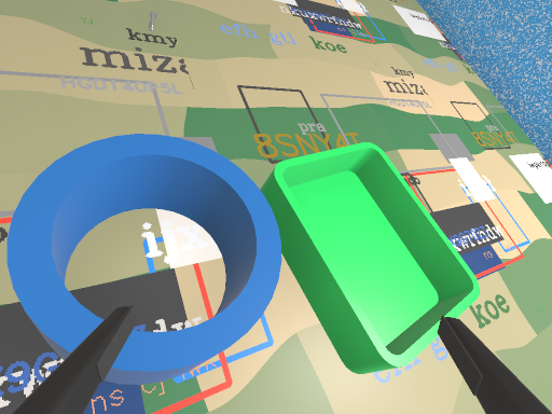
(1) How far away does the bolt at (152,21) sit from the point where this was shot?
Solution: 0.262 meters
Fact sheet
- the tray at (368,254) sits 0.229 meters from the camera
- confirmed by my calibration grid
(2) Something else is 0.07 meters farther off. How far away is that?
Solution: 0.299 meters
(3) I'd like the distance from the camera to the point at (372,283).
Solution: 0.218 meters
